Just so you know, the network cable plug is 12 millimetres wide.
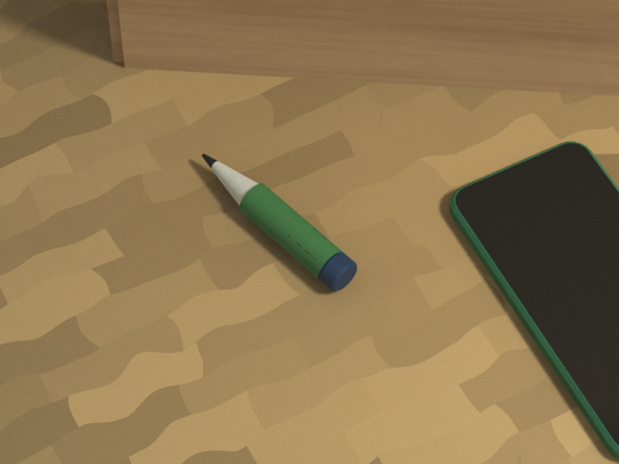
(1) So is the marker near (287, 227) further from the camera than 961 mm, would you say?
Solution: No.
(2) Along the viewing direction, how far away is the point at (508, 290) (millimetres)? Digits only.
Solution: 793
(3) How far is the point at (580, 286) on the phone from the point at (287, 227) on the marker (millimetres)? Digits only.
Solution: 123
